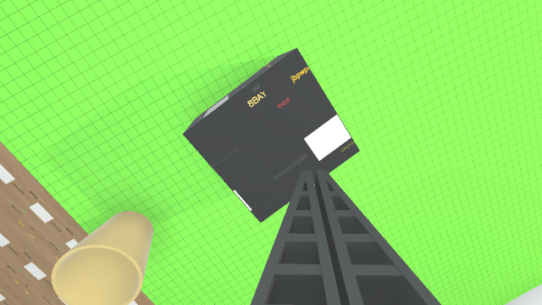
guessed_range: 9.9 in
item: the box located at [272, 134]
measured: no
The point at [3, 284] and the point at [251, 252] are 60.1 in apart.
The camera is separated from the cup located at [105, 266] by 11.1 in.
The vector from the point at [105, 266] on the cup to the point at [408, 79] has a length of 16.3 in.
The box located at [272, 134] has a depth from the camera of 8.7 in.
